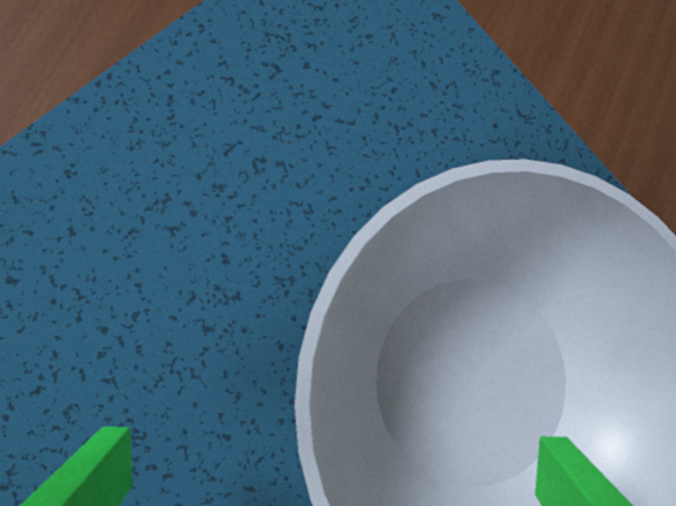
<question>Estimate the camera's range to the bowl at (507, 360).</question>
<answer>0.15 m</answer>
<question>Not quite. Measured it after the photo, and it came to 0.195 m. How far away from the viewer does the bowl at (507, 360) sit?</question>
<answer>0.195 m</answer>
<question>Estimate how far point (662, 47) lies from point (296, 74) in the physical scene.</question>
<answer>0.172 m</answer>
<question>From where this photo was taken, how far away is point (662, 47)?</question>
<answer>0.237 m</answer>
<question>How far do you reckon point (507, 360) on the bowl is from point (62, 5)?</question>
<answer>0.211 m</answer>
